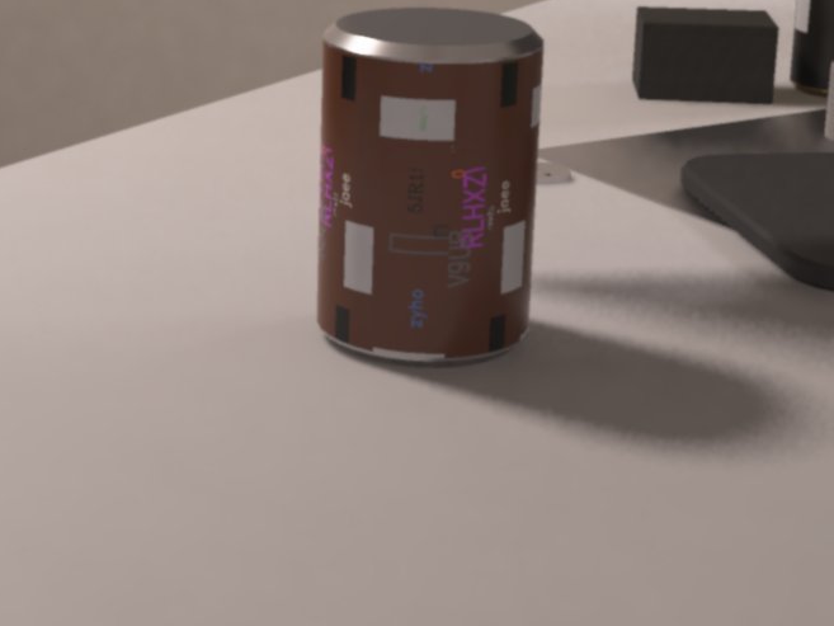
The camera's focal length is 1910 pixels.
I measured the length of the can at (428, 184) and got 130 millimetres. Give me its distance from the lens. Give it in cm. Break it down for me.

Real size ≈ 13.0 cm (from the question)
Edges: (424, 367), (434, 8)
Size in pixels = sqrt((434 - 424)^2 + (367 - 8)^2) = 359 px
Distance from the camera = focal length * real size / size in pixels = 1910 * 13.0 / 359 = 69.2 cm
